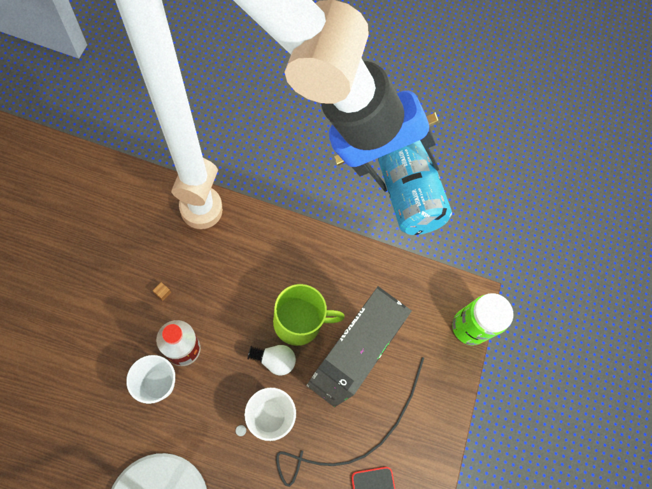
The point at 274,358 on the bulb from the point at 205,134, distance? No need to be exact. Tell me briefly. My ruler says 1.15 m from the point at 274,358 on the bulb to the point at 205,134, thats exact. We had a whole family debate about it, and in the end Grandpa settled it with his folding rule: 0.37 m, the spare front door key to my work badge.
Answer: Straight line: 1.15 m.
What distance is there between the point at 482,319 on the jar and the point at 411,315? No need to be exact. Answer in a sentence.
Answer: It comes to 0.16 m.
